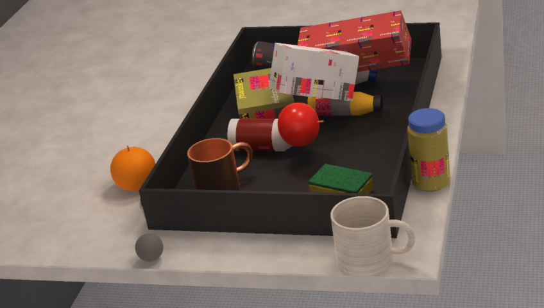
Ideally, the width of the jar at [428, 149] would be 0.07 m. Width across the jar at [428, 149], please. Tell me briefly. For the jar at [428, 149], the width is 0.06 m.
